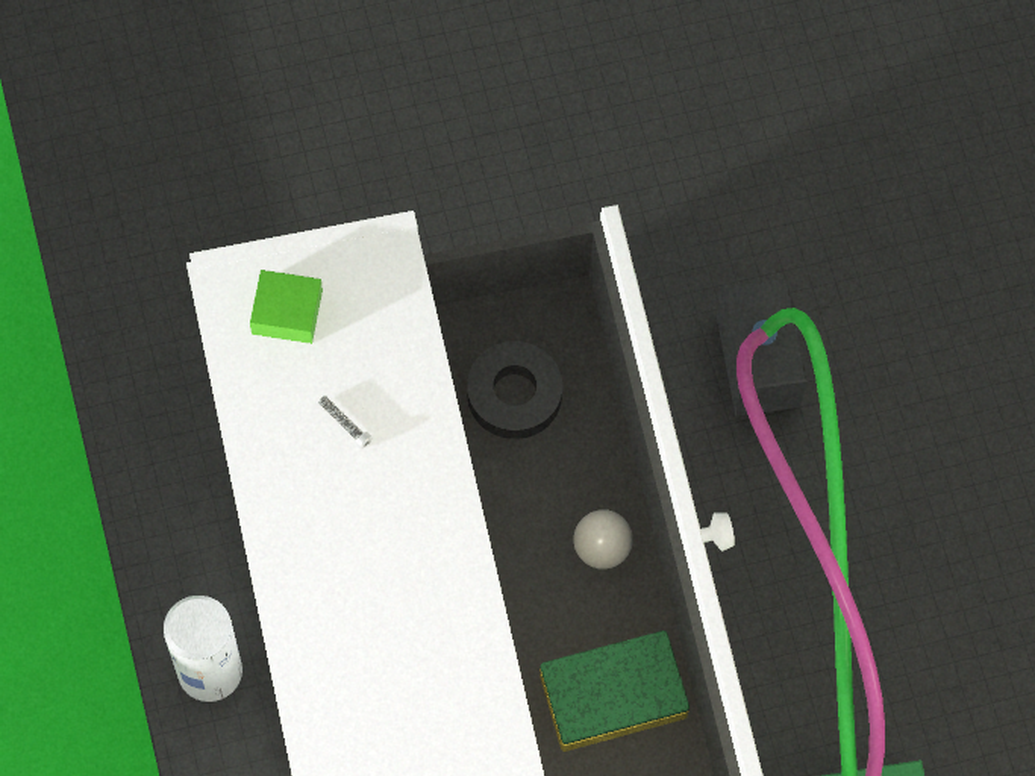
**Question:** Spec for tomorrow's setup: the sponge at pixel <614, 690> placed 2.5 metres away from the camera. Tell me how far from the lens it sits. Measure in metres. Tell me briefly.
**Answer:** Somewhere near 2.23 metres.

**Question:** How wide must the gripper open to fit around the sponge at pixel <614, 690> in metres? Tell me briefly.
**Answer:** I'd say 0.06 metres.

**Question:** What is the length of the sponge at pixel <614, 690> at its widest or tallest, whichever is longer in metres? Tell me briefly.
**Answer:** Looks like 0.1 metres.

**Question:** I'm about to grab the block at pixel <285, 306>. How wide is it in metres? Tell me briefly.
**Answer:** Around 0.04 metres, I'd say.

